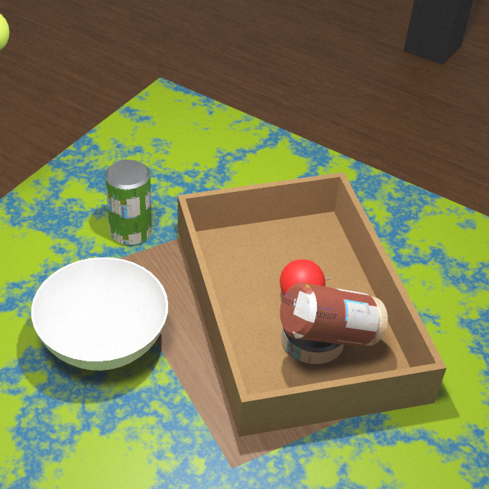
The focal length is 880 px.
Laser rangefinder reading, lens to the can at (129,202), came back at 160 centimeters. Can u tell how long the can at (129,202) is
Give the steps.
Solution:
Depth ~ 160.0 cm (your figure)
Edge pixels: (127, 159), (130, 244)
Span in the image = sqrt((130 - 127)**2 + (244 - 159)**2) = 85 px
Real span = depth * span in the image / focal length = 160.0 * 85 / 880 = 15.5 cm
